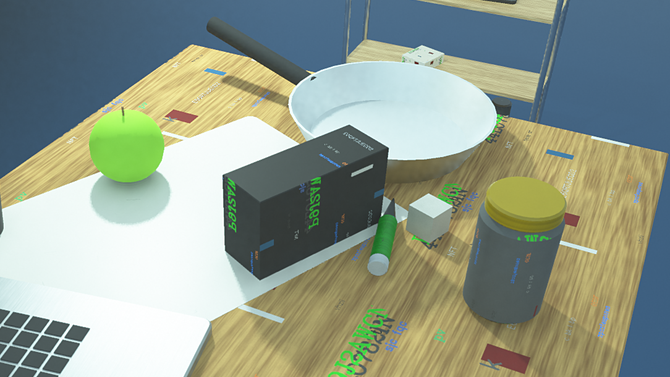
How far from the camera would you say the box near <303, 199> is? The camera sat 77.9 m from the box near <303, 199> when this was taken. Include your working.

77.9 m can't be right, so I'll go by the picture.
True size ≈ 17.0 cm
Edge pixels: (224, 234), (385, 169)
Apparent size = √((385 − 224)² + (234 − 169)²) = 174 px
Focal length ≈ 810 px
Distance = focal length × true size ÷ apparent size = 810 × 17.0 ÷ 174 = 79.1 cm
